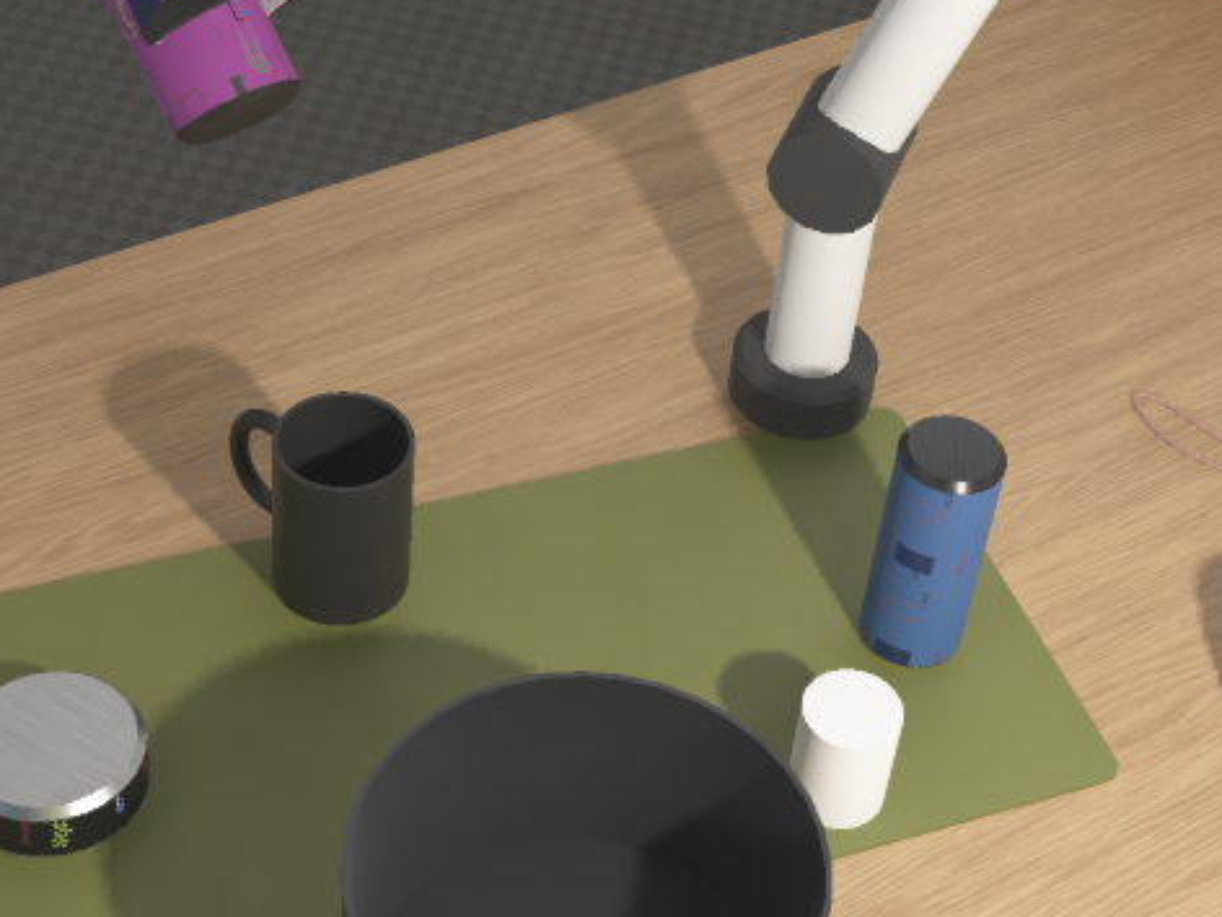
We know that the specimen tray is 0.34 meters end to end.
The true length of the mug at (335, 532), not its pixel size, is 0.12 meters.
